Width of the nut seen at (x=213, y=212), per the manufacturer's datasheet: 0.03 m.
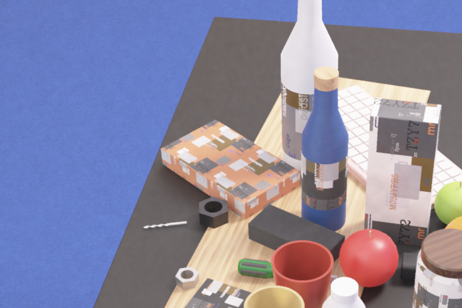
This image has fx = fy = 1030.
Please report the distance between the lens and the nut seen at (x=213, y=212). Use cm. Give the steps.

Physical span ≈ 3.0 cm (given)
Opposite edges: (199, 212), (227, 212)
Span in the image = 227 - 199 = 28 px
Depth = focal length · physical span / span in the image = 1030 · 3.0 / 28 = 110.4 cm
